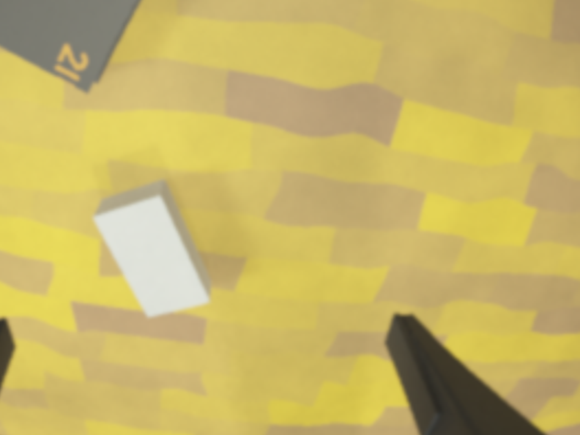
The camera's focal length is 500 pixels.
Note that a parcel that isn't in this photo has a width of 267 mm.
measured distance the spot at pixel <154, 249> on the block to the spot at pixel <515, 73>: 162 mm
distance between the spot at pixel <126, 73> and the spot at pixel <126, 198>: 49 mm
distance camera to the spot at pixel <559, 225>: 226 mm
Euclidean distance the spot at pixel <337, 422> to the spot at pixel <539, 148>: 187 mm
